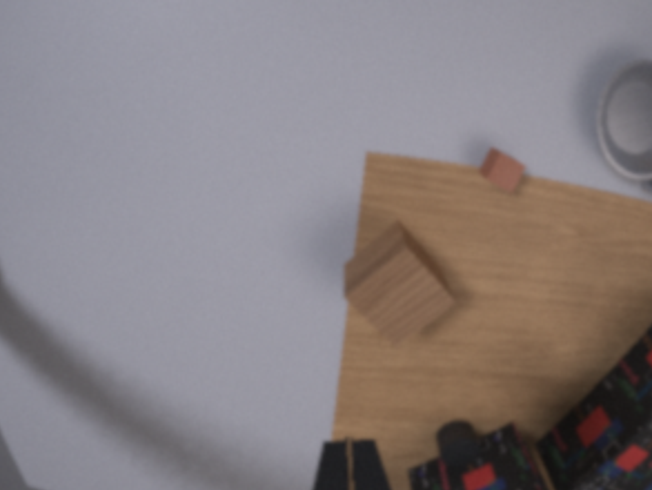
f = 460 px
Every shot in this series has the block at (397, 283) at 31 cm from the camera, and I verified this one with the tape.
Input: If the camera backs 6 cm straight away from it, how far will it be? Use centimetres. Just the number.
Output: 37
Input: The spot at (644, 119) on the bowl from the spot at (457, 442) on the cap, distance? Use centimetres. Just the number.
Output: 34.7
